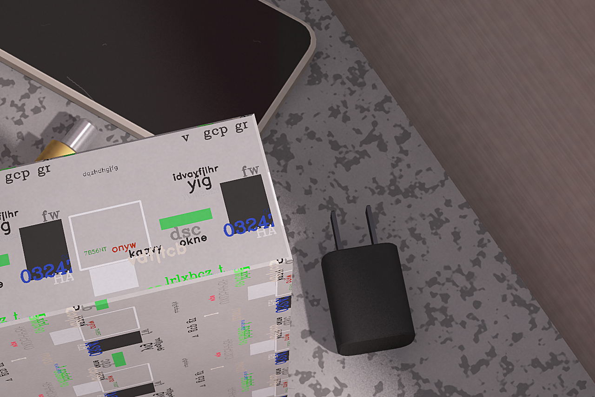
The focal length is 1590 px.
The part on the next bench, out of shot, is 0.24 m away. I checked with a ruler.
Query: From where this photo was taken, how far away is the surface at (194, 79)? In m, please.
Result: 0.584
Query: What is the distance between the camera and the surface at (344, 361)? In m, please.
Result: 0.553
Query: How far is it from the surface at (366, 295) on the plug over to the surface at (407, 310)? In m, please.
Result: 0.015
